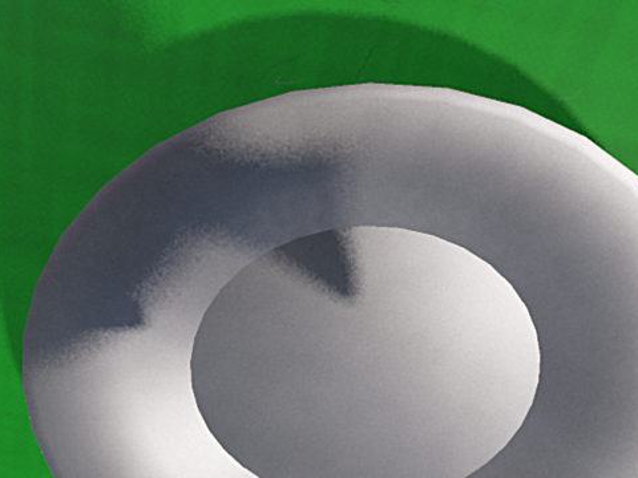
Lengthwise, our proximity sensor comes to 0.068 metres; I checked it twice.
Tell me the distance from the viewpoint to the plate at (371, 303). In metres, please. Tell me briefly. 0.154 metres or so.
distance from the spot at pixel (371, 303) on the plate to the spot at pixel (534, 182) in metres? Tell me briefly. I get 0.053 metres.
